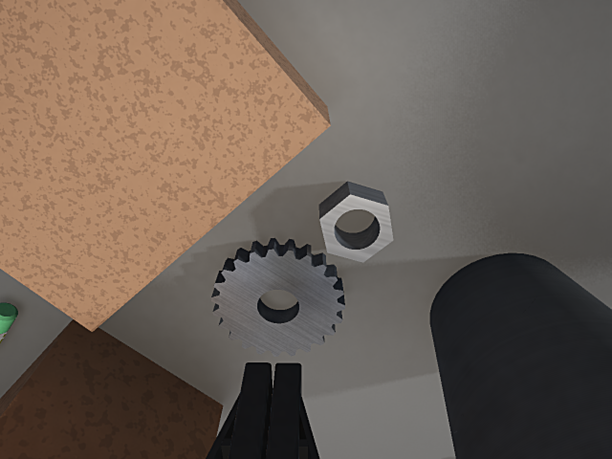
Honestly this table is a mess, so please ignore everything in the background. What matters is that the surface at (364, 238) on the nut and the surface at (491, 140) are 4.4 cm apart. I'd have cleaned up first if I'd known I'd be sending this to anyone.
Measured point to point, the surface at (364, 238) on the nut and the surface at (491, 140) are 4.4 cm apart.
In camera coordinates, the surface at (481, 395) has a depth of 9.6 cm.
